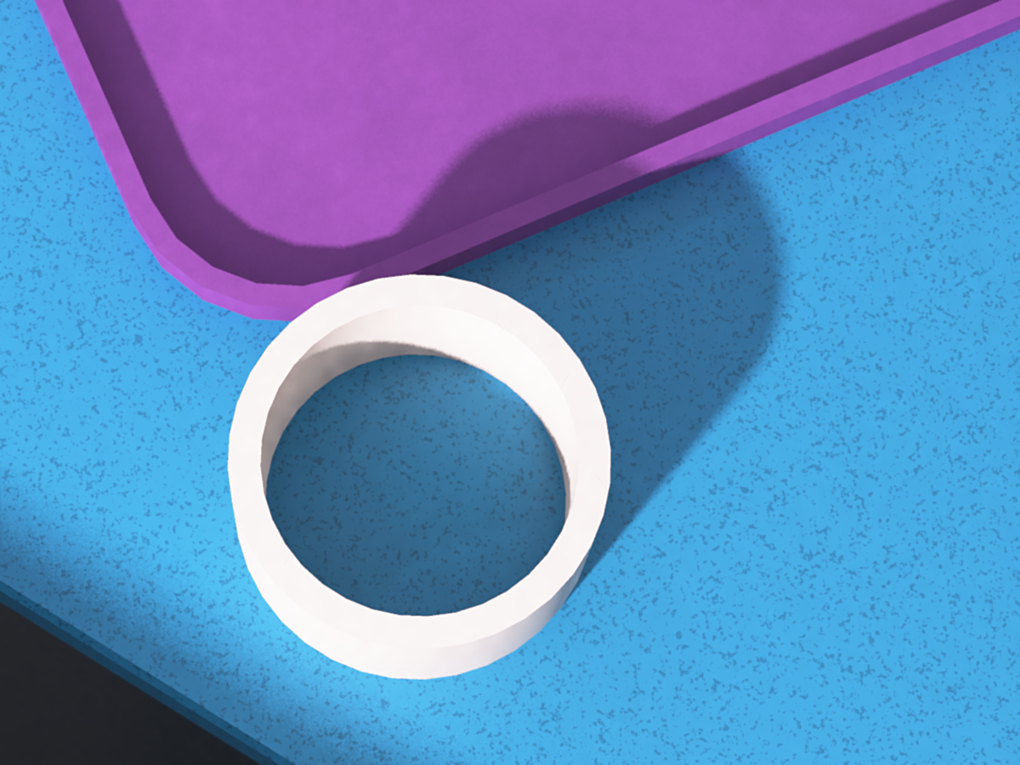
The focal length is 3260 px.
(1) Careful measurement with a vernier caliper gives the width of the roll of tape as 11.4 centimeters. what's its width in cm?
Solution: That's given as 11.4 centimeters.
